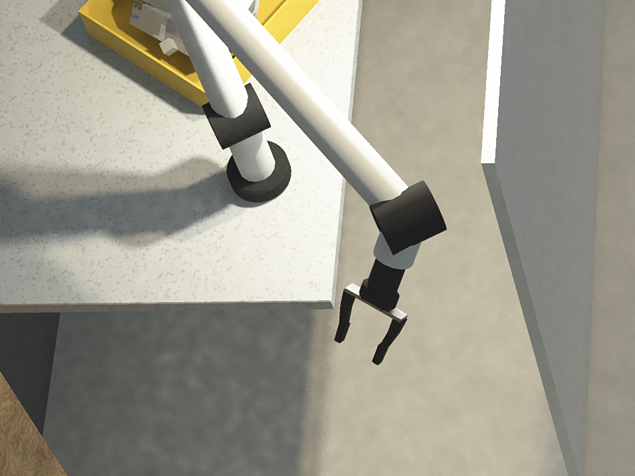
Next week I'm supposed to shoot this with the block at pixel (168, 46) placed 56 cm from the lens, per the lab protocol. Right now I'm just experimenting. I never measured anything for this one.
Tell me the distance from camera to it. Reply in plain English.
Roughly 487 cm.
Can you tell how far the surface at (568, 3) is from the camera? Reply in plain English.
Around 511 cm.
